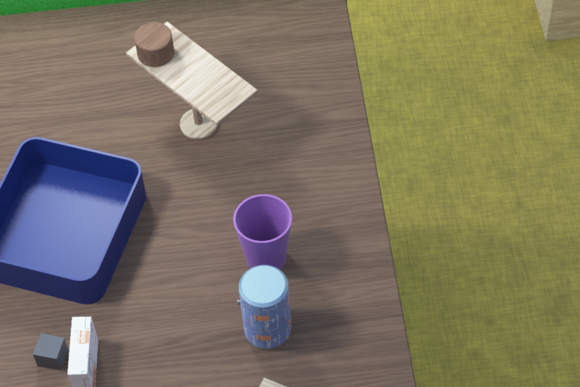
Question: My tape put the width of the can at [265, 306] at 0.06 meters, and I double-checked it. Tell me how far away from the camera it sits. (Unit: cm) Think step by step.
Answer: True size = 6.0 cm (as stated)
Edges: (241, 308), (289, 304)
Size in pixels = √((289 - 241)² + (308 - 304)²) = 48 px
Focal length ≈ 1440 px
Distance from the camera = focal length · true size / size in pixels = 1440 · 6.0 / 48 = 180.0 cm
